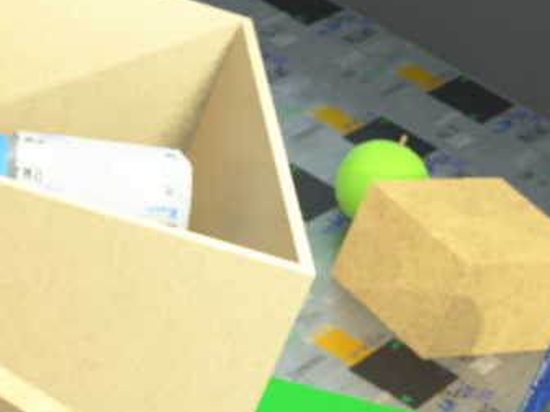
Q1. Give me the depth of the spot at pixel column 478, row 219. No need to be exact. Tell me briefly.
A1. Maybe 2.1 m.

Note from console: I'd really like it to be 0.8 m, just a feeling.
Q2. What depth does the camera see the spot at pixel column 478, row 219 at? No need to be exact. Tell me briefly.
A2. The spot at pixel column 478, row 219 sits about 2.1 m away.

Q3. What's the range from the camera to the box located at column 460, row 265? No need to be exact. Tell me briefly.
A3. It's 2 m away.

